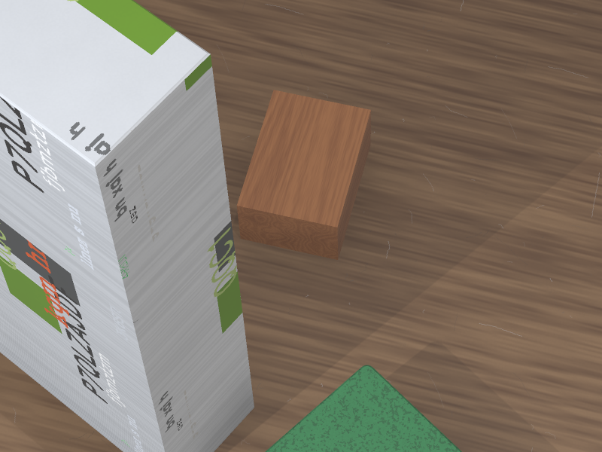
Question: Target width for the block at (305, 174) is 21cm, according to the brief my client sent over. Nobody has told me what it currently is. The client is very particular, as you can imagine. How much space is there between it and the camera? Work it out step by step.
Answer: Real size ≈ 5.6 cm
Edges: (251, 158), (358, 189)
Size in the image = √((358 − 251)² + (189 − 158)²) = 111 px
Focal length ≈ 1820 px
Distance from the camera = focal length × real size ÷ size in the image = 1820 × 5.6 ÷ 111 = 91.8 cm
